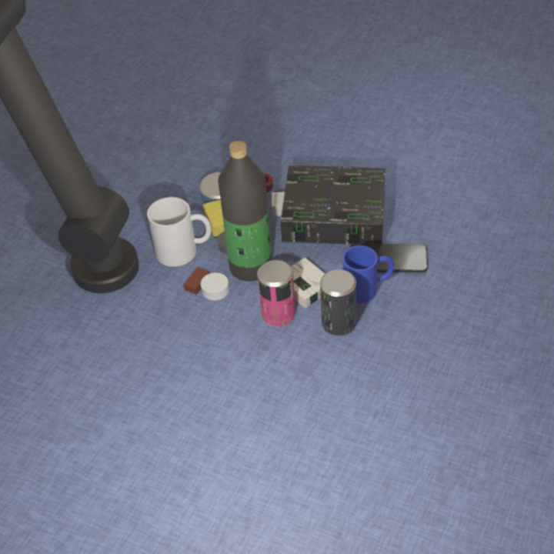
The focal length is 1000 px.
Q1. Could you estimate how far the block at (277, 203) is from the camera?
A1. About 6.9 ft

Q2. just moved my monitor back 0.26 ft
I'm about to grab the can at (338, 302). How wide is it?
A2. About 0.2 ft

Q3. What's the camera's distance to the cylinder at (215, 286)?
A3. About 6.4 ft

